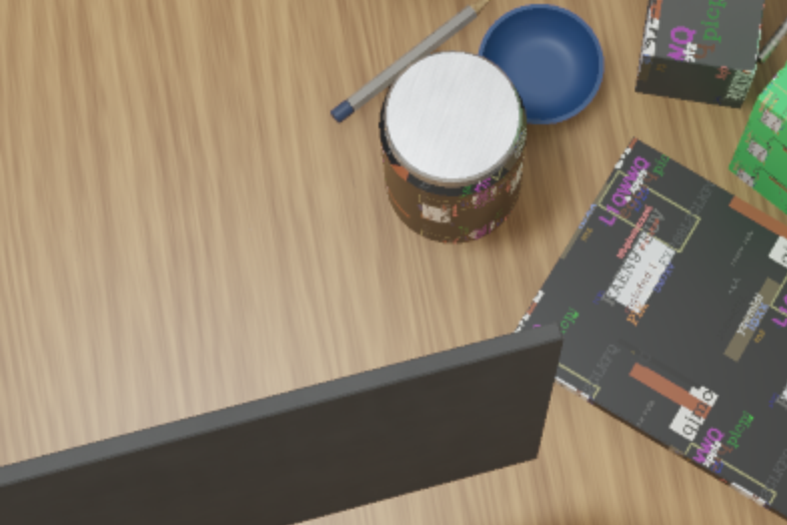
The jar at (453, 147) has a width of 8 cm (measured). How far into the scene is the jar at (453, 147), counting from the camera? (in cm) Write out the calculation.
Real span ~ 8.0 cm (as stated)
Opposite edges: (381, 147), (523, 147)
Span in the image = 523 - 381 = 142 px
Focal length ~ 2300 px
Distance = focal length * real span / span in the image = 2300 * 8.0 / 142 = 129.6 cm
